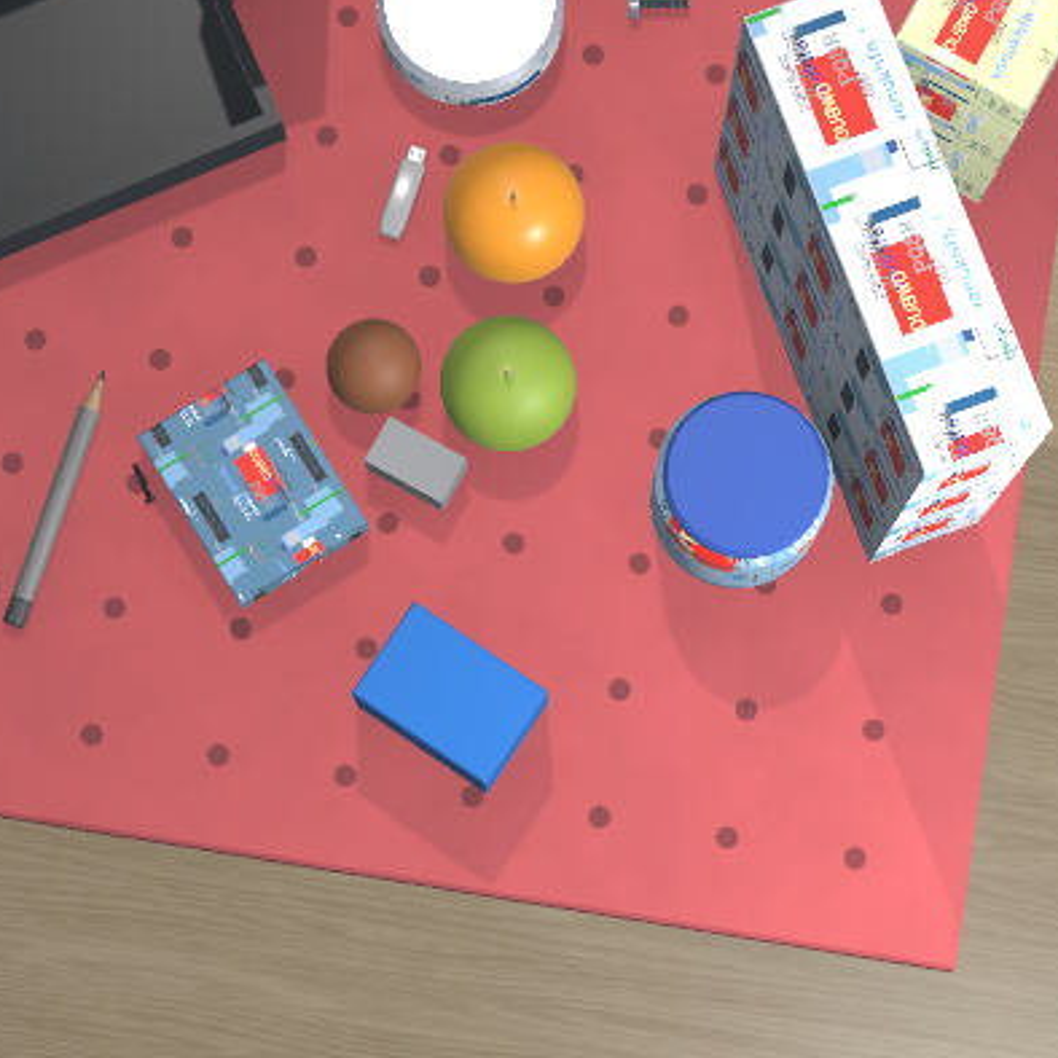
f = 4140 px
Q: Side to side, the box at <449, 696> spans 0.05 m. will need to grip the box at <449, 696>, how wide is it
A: 0.05 m
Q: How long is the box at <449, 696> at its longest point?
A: around 0.08 m
